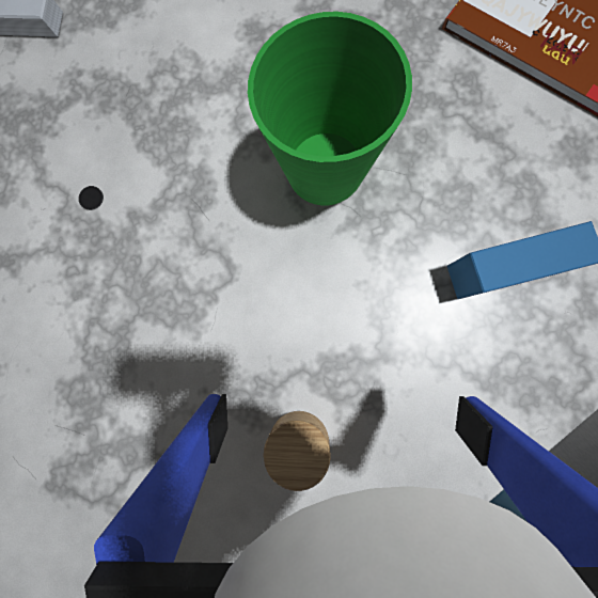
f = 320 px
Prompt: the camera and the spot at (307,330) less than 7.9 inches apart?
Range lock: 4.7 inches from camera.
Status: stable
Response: Yep.

